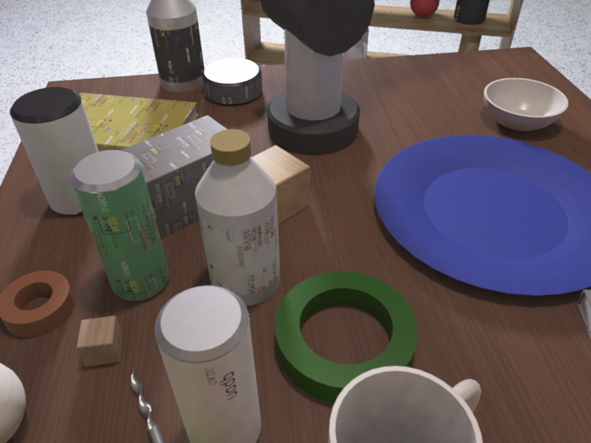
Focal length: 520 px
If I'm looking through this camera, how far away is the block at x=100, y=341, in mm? about 407 millimetres
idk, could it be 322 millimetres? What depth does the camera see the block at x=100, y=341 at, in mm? about 407 millimetres
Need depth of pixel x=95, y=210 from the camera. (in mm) about 394 millimetres
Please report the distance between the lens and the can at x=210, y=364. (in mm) about 278 millimetres
